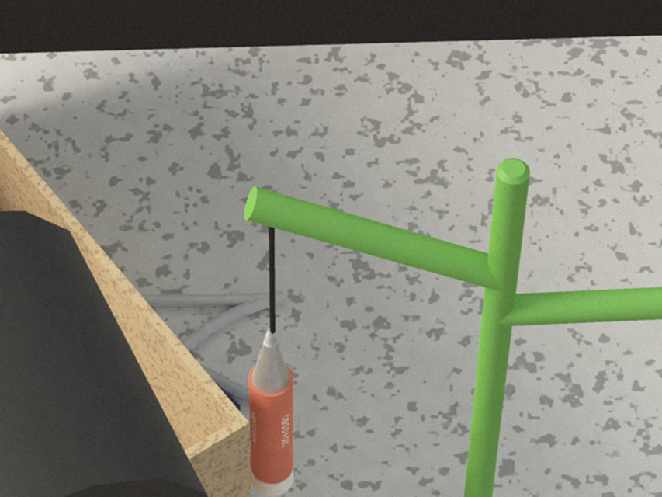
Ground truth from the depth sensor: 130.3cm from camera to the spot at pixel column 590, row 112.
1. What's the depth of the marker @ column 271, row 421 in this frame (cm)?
97.9cm
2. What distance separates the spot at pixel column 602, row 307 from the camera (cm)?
92.1cm
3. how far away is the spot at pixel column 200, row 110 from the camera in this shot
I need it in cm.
130.1cm
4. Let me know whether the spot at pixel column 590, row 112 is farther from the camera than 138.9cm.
No
